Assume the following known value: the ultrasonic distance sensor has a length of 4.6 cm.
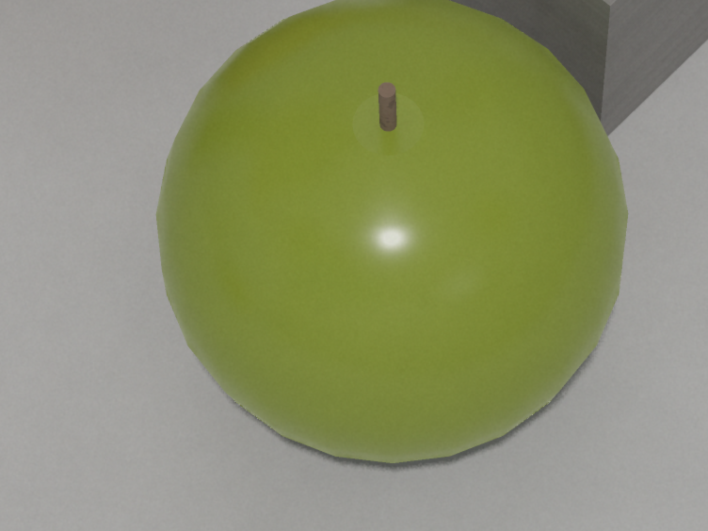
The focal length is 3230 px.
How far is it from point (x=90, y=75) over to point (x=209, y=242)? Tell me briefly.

About 8.4 cm apart.

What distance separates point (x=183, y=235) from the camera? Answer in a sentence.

The depth is 48 cm.

